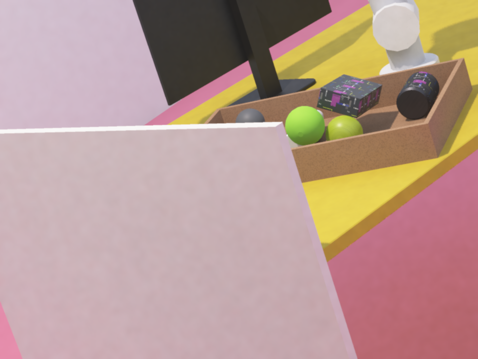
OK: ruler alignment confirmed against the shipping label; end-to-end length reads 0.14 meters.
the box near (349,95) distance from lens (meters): 3.4
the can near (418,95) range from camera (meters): 3.4
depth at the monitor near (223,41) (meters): 3.9
